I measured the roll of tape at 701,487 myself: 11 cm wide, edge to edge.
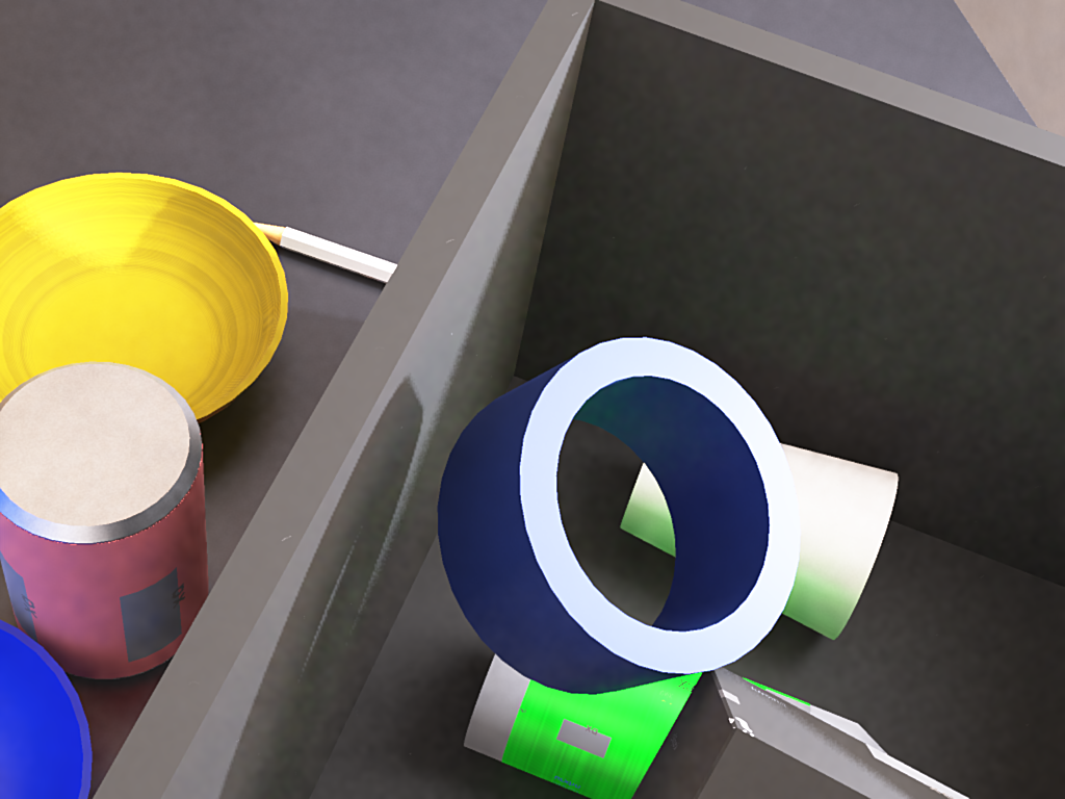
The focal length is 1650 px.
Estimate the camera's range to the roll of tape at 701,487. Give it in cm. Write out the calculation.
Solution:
Physical size = 11.0 cm (given)
Edges: (459, 606), (780, 445)
Size in pixels = √((780 − 459)² + (606 − 445)²) = 359 px
Depth = focal length × physical size ÷ size in pixels = 1650 × 11.0 ÷ 359 = 50.6 cm
